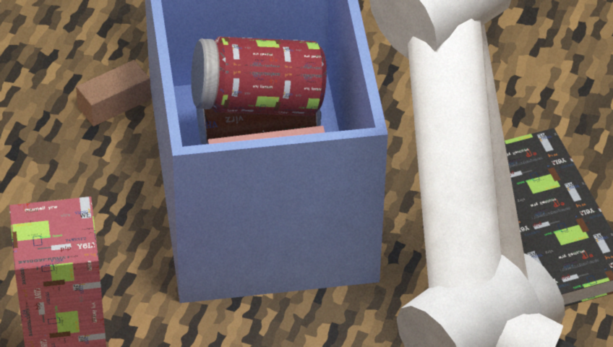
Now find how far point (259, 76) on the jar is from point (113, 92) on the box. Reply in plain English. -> Looks like 0.24m.
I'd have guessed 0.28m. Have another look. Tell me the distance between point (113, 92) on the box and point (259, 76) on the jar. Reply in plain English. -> Somewhere around 0.24m.
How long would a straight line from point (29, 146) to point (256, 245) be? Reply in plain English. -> ~0.32m
